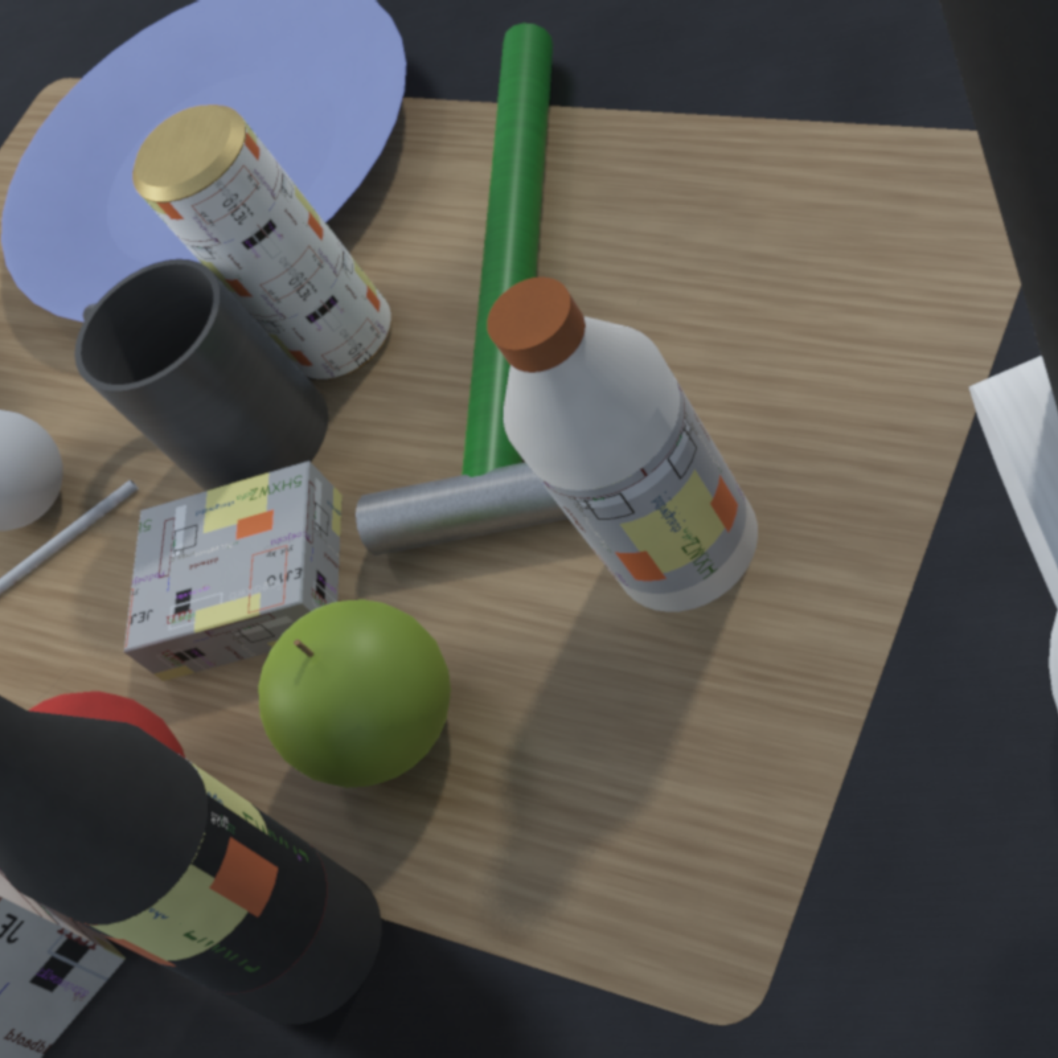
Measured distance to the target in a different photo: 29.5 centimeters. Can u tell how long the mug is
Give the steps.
Depth ≈ 74.6 cm
Edges: (114, 287), (278, 470)
Apparent size = √((278 - 114)² + (470 - 287)²) = 246 px
Focal length ≈ 1690 px
True size = depth × apparent size / focal length = 74.6 × 246 / 1690 = 10.9 cm
